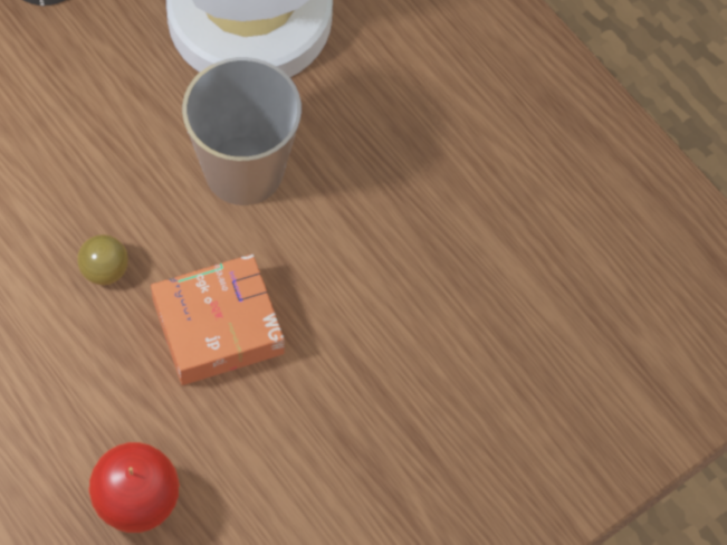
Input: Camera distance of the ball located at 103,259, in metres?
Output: Approx. 1.67 m.
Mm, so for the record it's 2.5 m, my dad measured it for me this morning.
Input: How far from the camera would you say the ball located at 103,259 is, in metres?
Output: 2.5 m.
